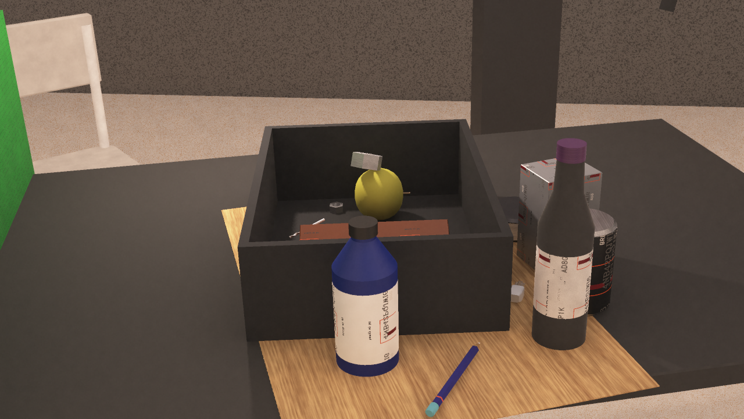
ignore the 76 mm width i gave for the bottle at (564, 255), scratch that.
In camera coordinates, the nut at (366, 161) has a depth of 1245 mm.
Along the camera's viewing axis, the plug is 1077 mm out.
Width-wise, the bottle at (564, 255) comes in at 58 mm.
